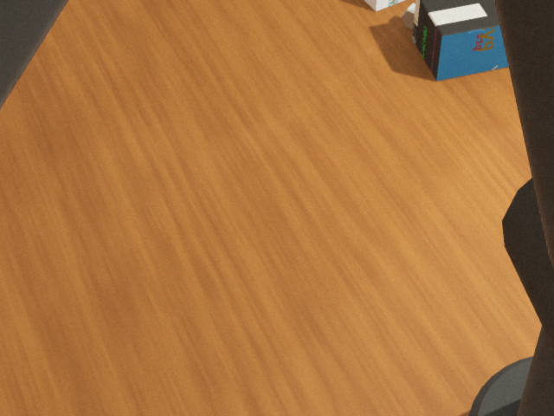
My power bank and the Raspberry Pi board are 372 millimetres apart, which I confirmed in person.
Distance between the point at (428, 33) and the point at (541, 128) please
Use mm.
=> Approx. 396 millimetres
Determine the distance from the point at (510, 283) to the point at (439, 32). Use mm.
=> Approx. 179 millimetres
